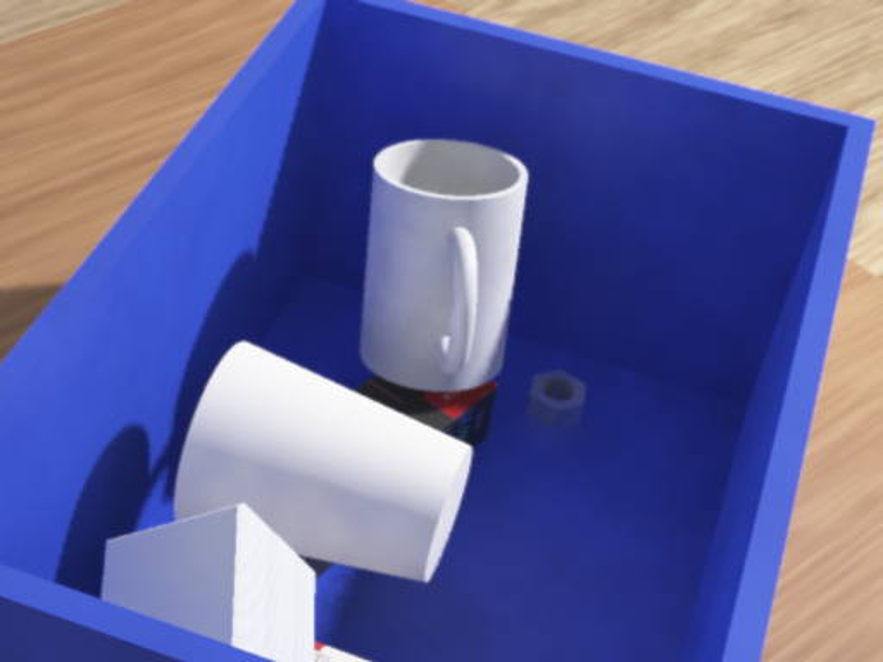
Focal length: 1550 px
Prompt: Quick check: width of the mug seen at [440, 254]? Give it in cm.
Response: 6.5

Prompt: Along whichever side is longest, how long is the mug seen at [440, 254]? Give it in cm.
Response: 11.4

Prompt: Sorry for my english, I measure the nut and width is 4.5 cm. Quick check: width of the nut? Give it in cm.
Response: 4.5

